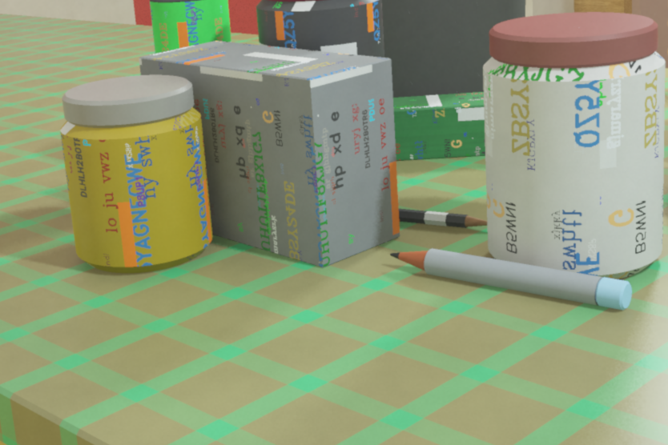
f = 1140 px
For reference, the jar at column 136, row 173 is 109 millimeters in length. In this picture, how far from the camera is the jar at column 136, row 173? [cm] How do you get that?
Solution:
Physical span = 10.9 cm (your figure)
Endpoints: (124, 77), (149, 272)
Apparent span = √((149 − 124)² + (272 − 77)²) = 197 px
Depth = focal length × physical span ÷ apparent span = 1140 × 10.9 ÷ 197 = 63.1 cm
